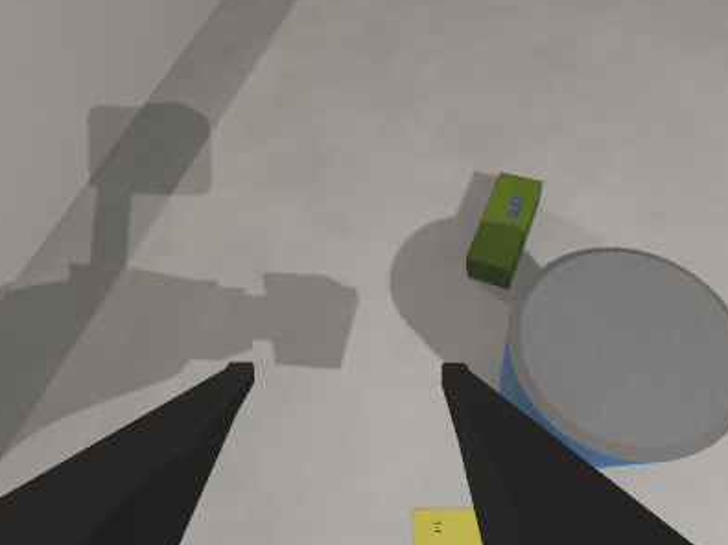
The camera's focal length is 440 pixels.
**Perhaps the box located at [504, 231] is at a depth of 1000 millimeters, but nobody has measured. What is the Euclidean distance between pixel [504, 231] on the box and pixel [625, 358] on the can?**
127 millimeters

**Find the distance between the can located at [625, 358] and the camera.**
146 millimeters

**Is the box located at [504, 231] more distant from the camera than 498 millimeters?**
no

